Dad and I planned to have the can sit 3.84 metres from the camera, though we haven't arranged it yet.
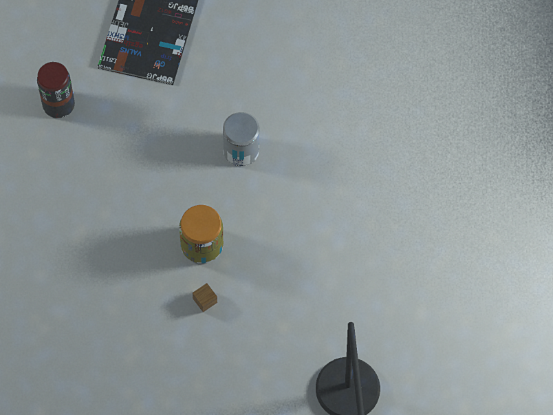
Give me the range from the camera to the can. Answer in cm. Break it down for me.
Physical span ≈ 7.2 cm
Endpoints: (223, 139), (258, 139)
Apparent span = 258 - 223 = 35 px
Focal length ≈ 1790 px
Depth = focal length × physical span / apparent span = 1790 × 7.2 / 35 = 368.2 cm
